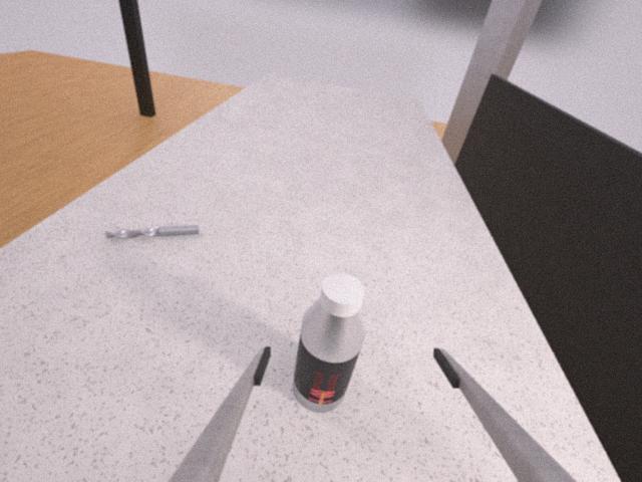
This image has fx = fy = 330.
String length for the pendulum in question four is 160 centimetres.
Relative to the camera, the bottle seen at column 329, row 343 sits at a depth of 23 centimetres.
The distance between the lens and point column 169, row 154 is 64.6 centimetres.
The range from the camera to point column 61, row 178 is 203.2 centimetres.
